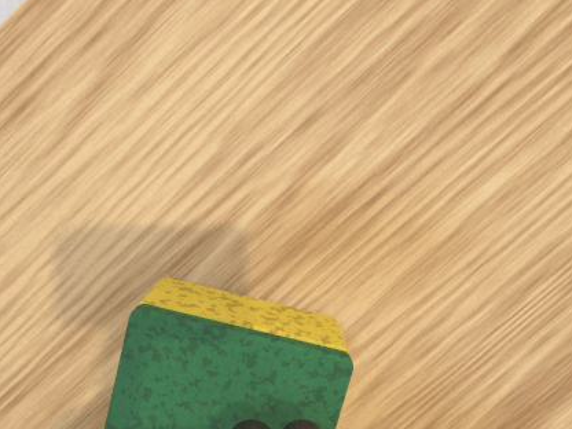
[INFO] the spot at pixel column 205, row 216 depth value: 15.8 centimeters
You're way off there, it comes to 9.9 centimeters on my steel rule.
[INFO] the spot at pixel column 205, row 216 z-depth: 9.9 centimeters
